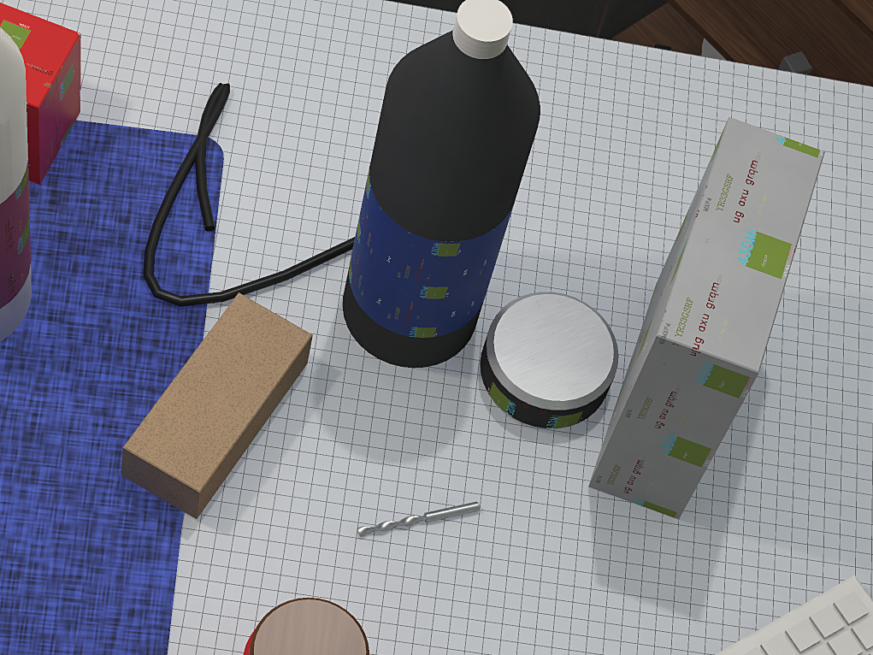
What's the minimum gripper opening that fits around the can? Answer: 8 cm
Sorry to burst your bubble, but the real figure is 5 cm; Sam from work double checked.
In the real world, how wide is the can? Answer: 5 cm
